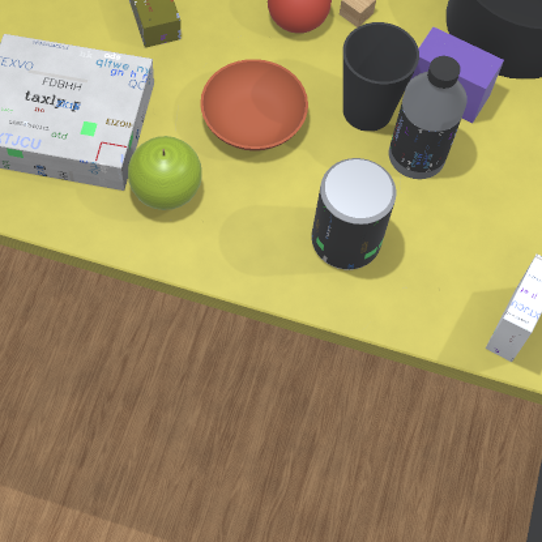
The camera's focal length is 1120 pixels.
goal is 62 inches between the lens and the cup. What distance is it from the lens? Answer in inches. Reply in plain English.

49 inches or so.

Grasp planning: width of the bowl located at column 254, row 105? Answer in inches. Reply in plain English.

Around 5 inches, I'd say.

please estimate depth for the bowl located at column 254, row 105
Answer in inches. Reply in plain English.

Maybe 50 inches.

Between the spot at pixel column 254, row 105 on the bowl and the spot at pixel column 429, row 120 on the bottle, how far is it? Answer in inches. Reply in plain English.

Straight line: 9 inches.

